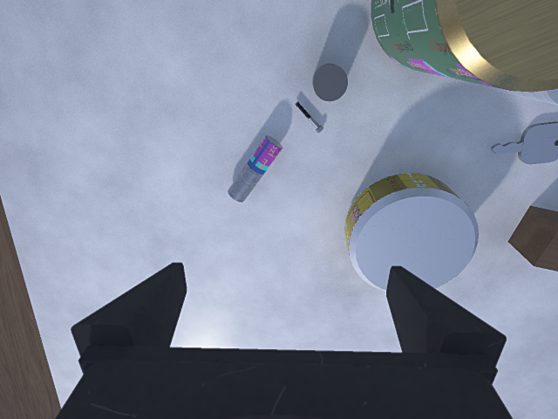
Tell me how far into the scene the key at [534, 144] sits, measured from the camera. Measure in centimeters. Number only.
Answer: 21.6
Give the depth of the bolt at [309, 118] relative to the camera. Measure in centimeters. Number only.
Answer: 21.7
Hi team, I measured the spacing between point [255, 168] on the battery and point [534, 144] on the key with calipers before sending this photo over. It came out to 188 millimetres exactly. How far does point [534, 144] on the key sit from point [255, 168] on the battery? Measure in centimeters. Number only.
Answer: 18.8
